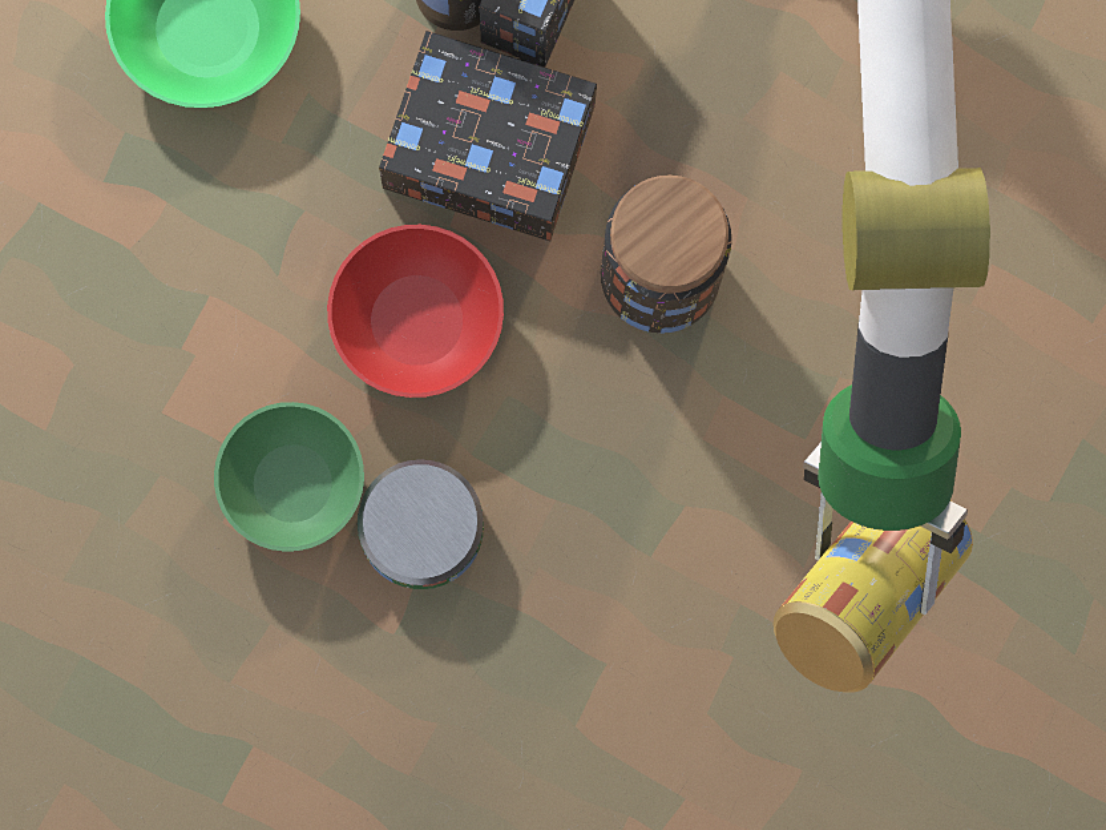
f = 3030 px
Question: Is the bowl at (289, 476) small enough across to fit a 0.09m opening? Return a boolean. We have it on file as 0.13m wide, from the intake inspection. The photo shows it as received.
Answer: false

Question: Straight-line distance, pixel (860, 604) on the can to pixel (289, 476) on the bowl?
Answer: 0.66m

